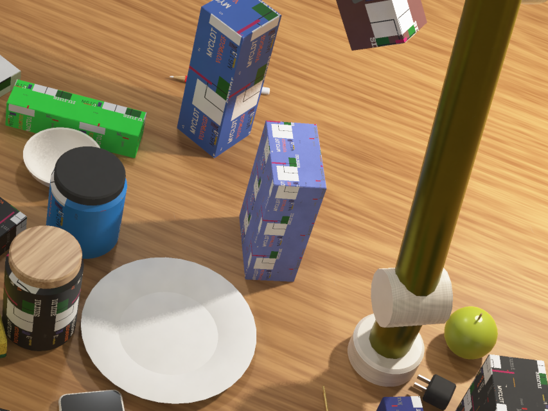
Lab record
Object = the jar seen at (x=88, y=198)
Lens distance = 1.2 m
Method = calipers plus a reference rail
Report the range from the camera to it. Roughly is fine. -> 1.2 m
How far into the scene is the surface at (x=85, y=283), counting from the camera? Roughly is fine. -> approximately 1.3 m
